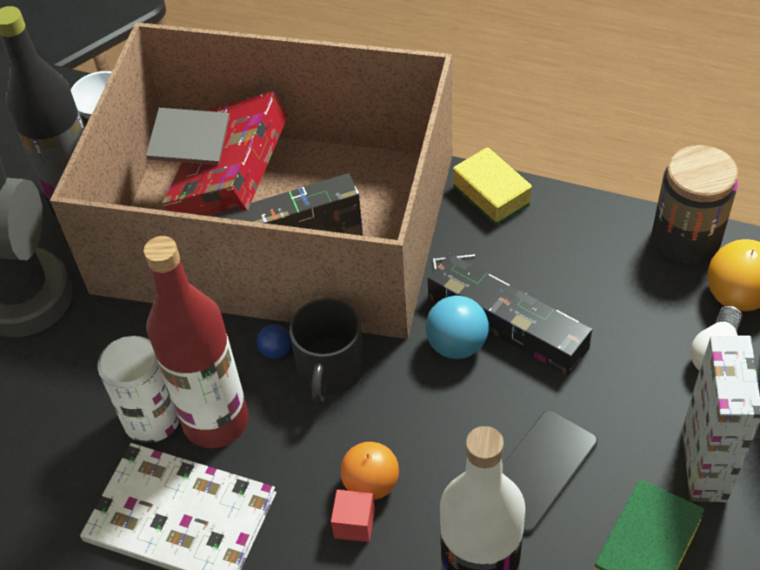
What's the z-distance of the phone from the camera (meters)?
1.28m

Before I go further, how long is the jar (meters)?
0.14m

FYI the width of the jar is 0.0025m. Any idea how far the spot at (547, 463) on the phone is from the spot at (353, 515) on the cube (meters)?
0.22m

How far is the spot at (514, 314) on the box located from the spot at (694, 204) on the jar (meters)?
0.24m

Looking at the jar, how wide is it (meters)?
Roughly 0.08m. The 0.0025m figure must have the wrong number or unit.

